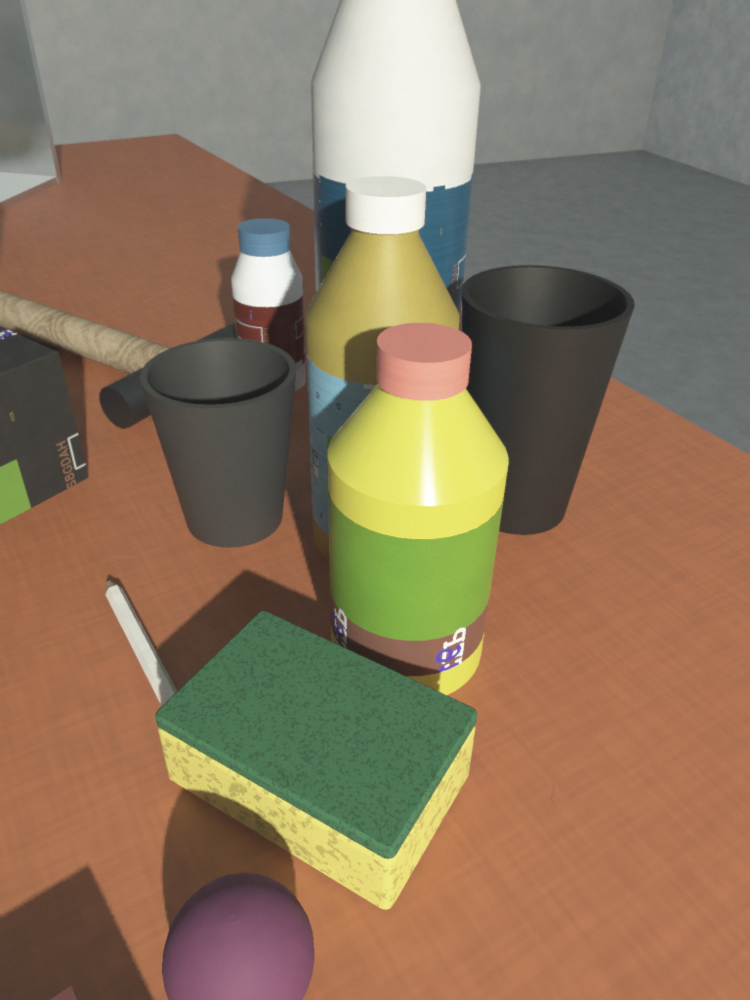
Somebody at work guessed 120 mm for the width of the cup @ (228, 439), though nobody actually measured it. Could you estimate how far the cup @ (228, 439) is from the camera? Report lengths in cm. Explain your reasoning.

Physical span ≈ 5.8 cm
Edge pixels: (166, 460), (291, 420)
Apparent span = sqrt((291 - 166)^2 + (460 - 420)^2) = 131 px
Focal length ≈ 780 px
Distance from the camera = focal length * physical span / apparent span = 780 * 5.8 / 131 = 34.5 cm
